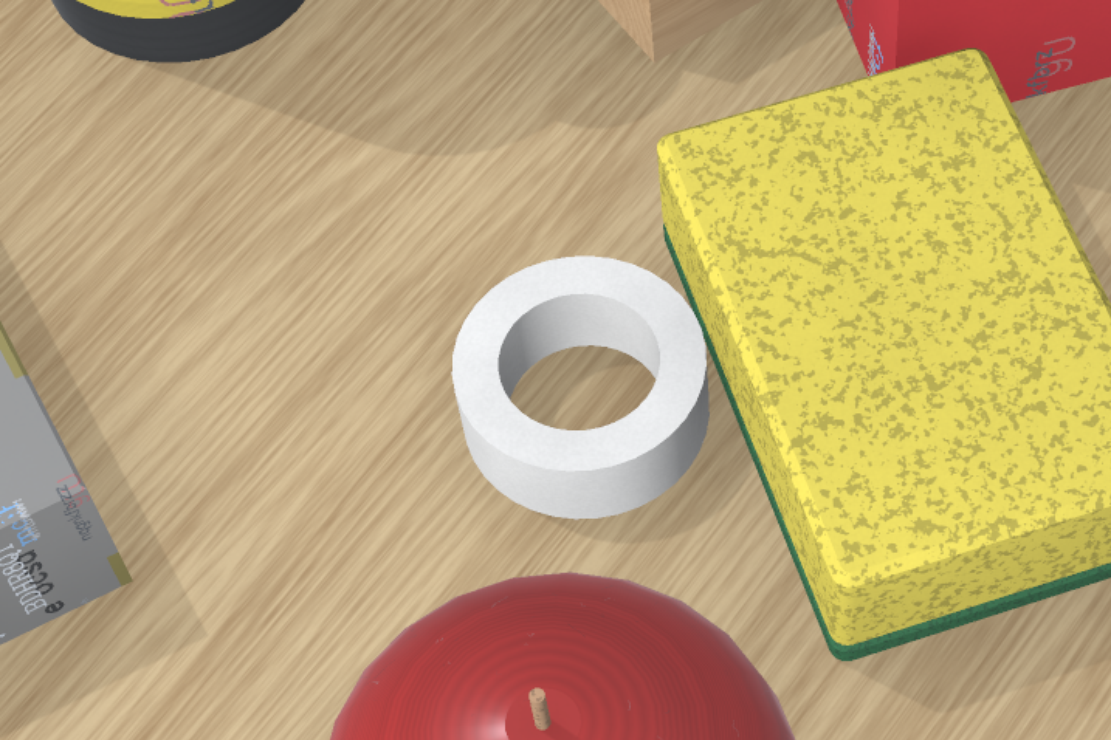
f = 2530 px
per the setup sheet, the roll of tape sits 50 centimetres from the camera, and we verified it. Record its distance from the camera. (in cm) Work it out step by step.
Depth ≈ 50.0 cm (as stated)
So the depth is 50.0 cm.
